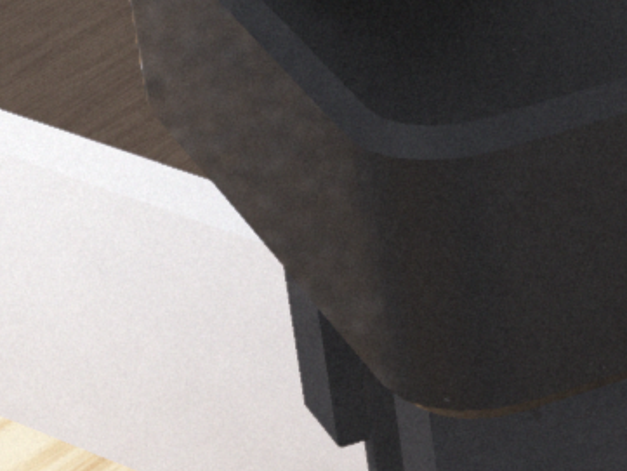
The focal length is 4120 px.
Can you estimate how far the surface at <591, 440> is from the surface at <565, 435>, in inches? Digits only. 0.2
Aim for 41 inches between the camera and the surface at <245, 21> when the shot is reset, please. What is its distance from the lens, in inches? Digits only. 24.5
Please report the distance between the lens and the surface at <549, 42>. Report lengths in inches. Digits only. 23.4
